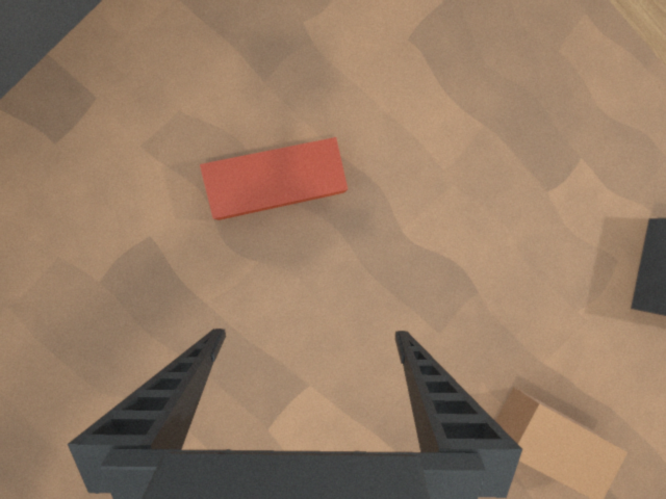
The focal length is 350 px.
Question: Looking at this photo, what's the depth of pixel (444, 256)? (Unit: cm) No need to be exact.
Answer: ~33 cm

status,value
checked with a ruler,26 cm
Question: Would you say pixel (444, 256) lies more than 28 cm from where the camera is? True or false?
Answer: False

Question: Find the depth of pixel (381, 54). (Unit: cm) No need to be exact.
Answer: ~25 cm

